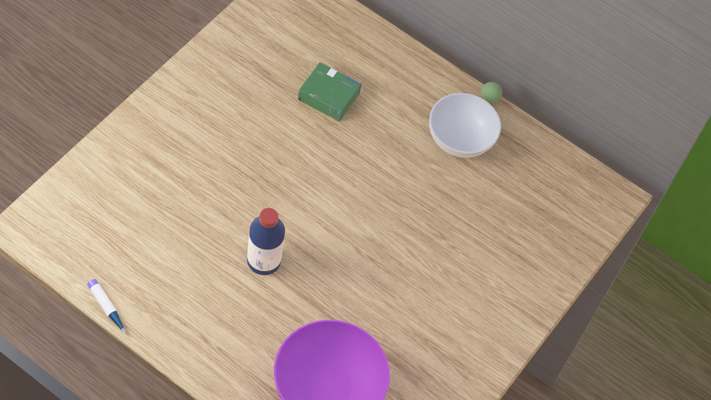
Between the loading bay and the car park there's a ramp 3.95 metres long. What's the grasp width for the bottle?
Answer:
0.06 metres.
